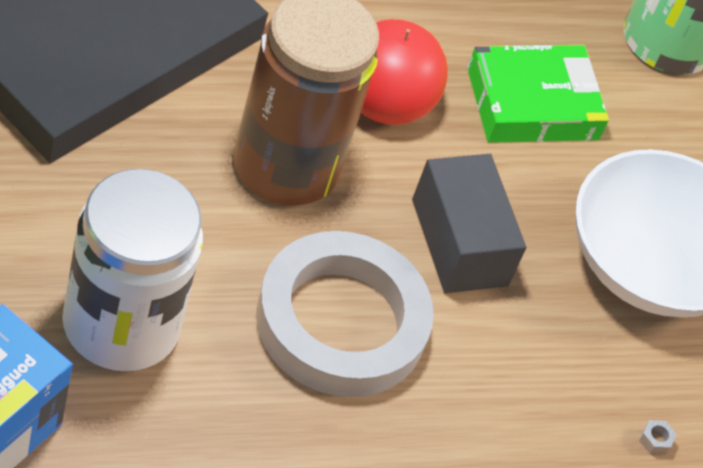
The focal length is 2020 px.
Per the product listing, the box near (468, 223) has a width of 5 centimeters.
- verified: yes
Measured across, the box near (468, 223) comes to 5 centimeters.
